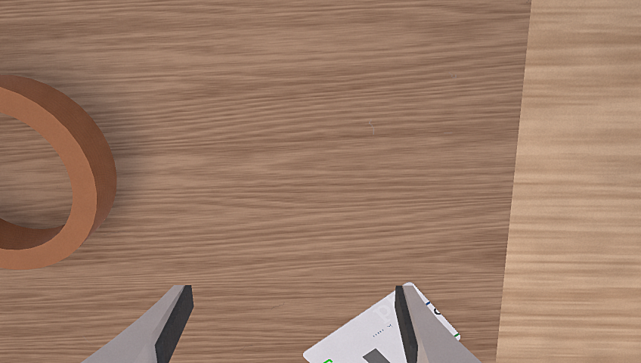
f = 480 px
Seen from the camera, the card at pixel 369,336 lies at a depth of 11.7 in.
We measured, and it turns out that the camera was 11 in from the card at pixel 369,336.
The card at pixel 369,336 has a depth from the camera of 11 in.
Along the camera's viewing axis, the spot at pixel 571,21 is 8.4 in out.
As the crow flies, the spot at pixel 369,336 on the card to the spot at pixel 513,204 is 4.4 in.
